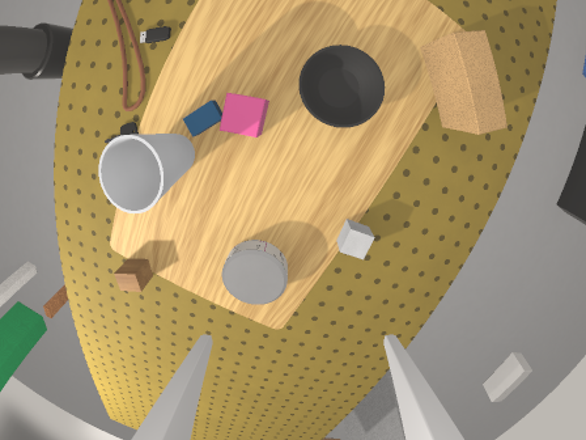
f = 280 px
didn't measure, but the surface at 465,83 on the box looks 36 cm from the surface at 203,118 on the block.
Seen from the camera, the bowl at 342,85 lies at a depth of 28.1 cm.
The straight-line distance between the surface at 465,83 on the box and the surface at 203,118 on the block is 27.3 cm.
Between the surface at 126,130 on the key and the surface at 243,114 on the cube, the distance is 16.9 cm.
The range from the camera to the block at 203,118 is 28.5 cm.
